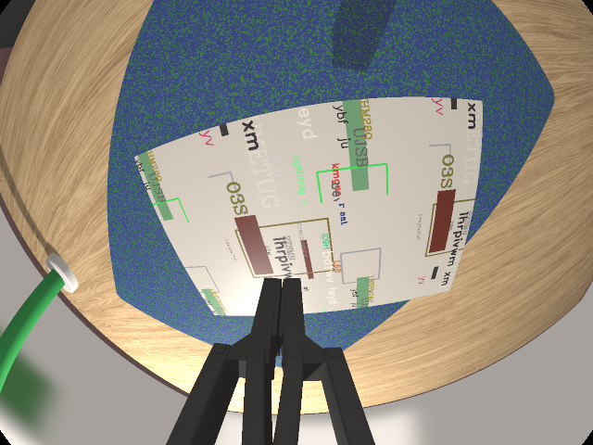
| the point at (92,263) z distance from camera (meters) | 0.243 |
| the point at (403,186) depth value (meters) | 0.161 |
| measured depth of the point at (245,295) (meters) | 0.235 |
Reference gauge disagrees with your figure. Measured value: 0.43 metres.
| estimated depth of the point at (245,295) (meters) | 0.43 |
